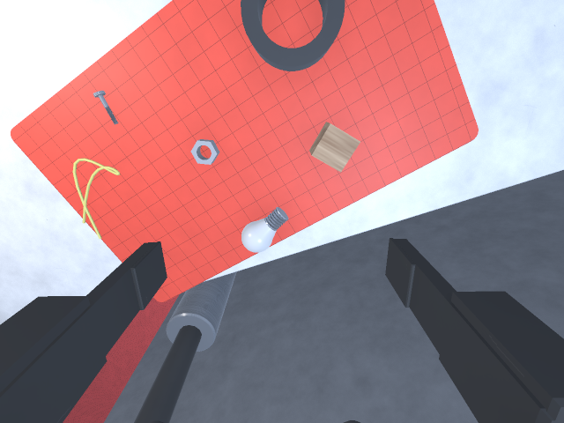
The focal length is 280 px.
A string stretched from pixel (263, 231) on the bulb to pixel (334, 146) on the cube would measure 15.5 cm.
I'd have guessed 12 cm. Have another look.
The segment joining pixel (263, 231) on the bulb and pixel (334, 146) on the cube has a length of 15.5 cm.
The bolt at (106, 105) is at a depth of 38.2 cm.
